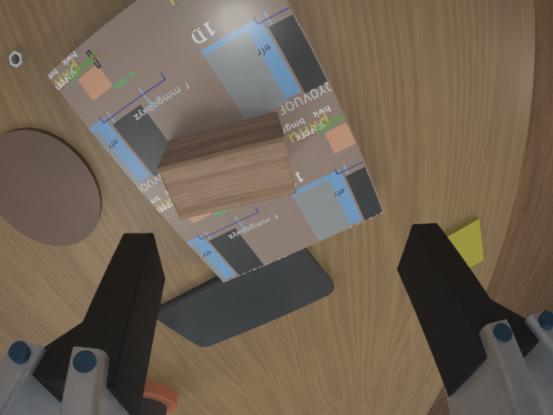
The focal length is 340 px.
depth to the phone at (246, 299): 28.1 centimeters.
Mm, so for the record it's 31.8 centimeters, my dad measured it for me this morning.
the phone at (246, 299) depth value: 31.8 centimeters.
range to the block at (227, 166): 17.2 centimeters.
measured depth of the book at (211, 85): 18.5 centimeters.
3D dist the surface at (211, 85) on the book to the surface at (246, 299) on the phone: 20.8 centimeters.
